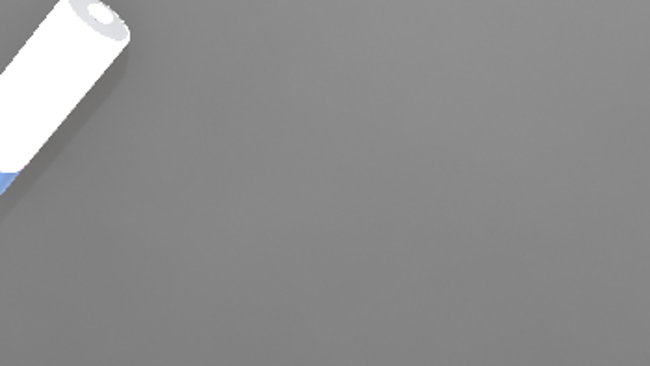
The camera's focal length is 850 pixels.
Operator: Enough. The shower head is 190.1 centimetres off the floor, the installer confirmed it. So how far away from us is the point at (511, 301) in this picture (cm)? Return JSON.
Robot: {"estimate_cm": 18.4}
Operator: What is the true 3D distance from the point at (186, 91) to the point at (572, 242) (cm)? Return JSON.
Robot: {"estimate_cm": 8.6}
